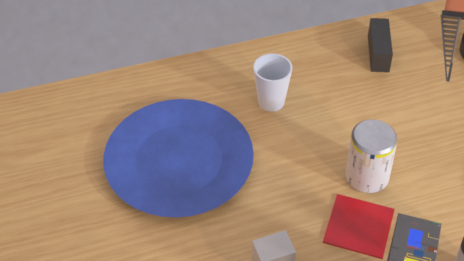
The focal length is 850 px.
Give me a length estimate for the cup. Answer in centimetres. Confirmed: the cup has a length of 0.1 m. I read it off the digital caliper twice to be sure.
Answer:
10
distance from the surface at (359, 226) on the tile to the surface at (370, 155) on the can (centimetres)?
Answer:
12
